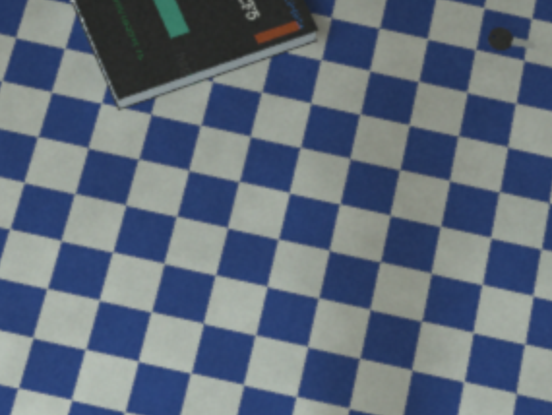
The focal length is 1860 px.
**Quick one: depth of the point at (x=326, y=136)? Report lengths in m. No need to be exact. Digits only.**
1.7

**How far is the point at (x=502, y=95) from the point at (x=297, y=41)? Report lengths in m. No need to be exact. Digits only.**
0.2

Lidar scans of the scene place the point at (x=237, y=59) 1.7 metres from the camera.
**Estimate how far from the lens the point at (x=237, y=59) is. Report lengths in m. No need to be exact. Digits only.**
1.7

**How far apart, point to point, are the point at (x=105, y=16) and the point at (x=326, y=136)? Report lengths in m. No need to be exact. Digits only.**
0.2

